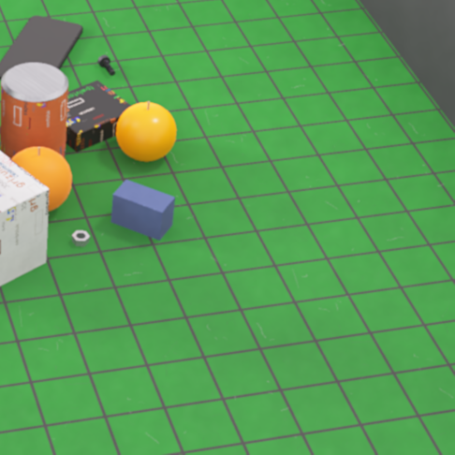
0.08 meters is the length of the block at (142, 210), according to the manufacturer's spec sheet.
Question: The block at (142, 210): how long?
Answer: 0.08 meters

